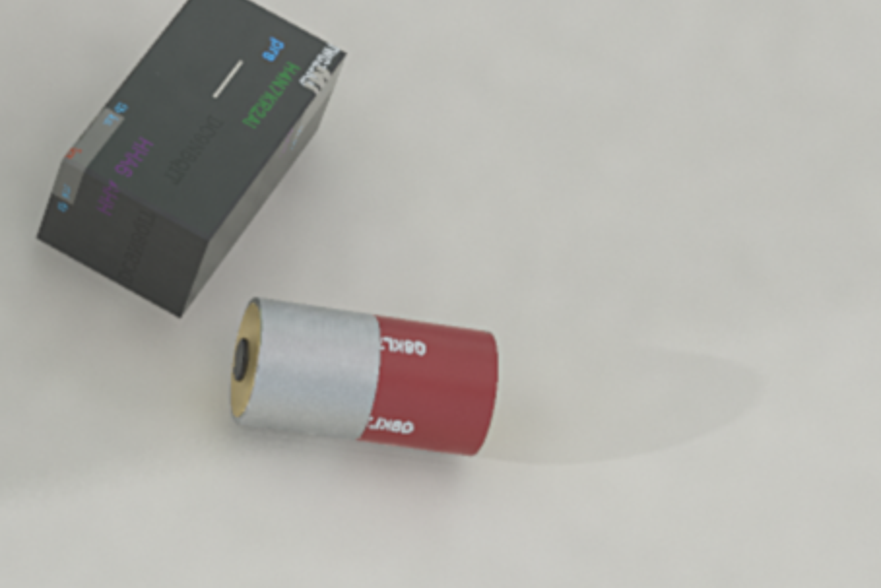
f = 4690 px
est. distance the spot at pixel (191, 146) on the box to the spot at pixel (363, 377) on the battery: 6.3cm
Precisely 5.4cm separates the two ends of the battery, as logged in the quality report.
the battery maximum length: 5.4cm
